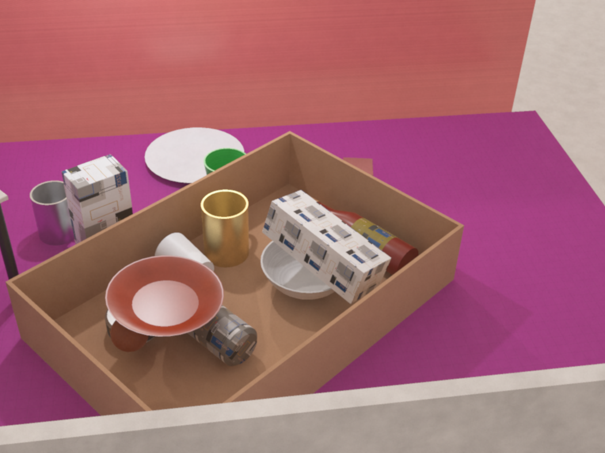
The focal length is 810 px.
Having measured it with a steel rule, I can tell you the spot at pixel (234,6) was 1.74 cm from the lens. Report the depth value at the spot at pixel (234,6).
Roughly 1.74 metres. The 1.74 cm figure must have the wrong number or unit.

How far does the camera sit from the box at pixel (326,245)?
About 1.27 metres

